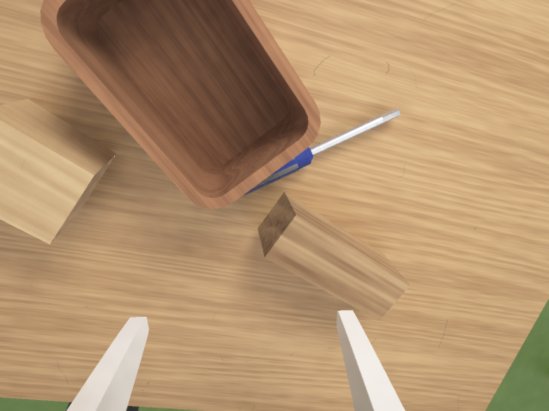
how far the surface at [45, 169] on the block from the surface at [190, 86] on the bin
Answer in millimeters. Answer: 77 millimetres.
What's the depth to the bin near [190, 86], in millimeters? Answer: 194 millimetres.
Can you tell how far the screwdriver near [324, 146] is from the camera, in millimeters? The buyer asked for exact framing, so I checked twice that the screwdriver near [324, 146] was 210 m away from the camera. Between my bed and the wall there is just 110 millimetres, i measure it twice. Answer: I think there's been a mix-up: it looks like 209 millimetres, not 210 m.
